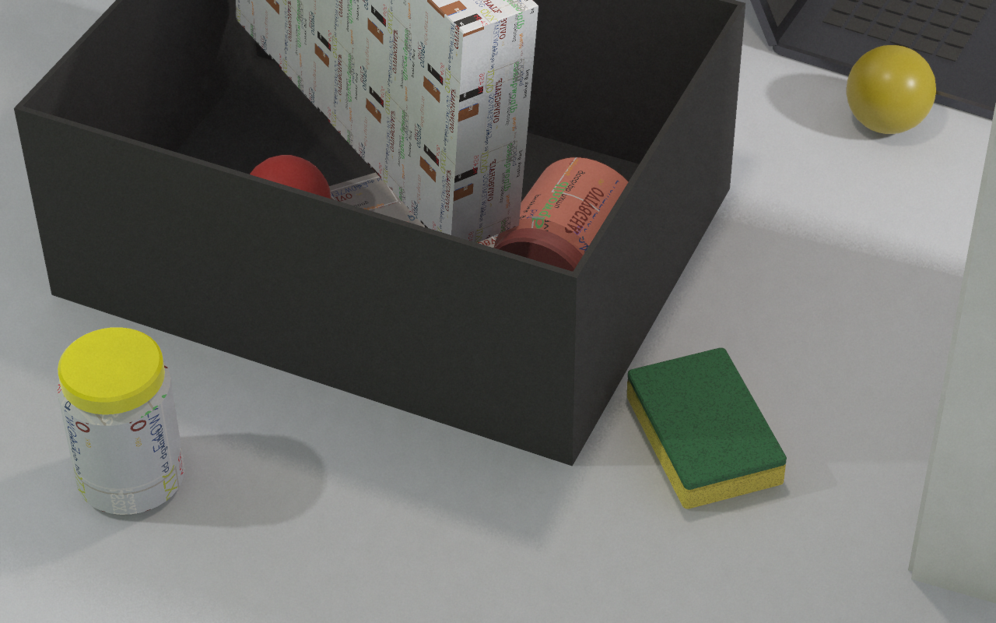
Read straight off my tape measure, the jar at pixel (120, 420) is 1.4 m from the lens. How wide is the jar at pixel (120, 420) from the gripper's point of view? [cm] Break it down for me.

Distance from the camera ≈ 140.0 cm (from the question)
Edge pixels: (66, 430), (175, 411)
Apparent size = sqrt((175 - 66)^2 + (430 - 411)^2) = 111 px
Focal length ≈ 2260 px
Actual size = distance from the camera * apparent size / focal length = 140.0 * 111 / 2260 = 6.9 cm
